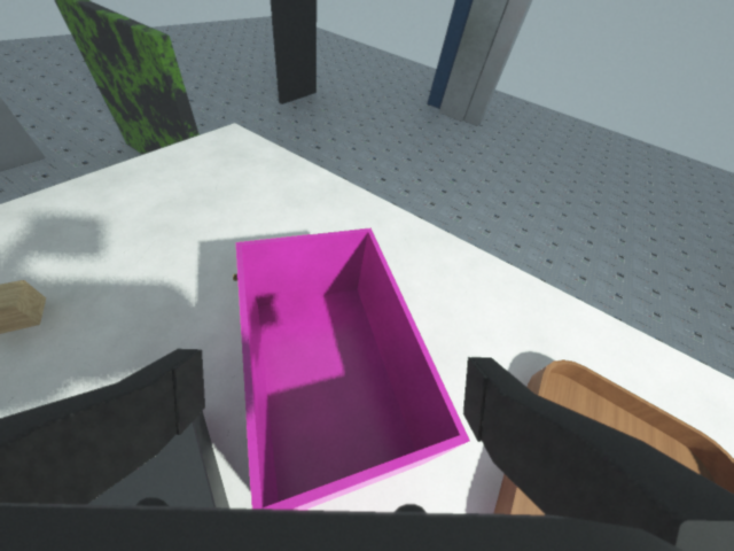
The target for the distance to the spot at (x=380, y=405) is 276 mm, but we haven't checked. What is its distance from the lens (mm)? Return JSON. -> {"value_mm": 246}
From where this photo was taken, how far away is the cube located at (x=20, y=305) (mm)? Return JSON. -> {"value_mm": 235}
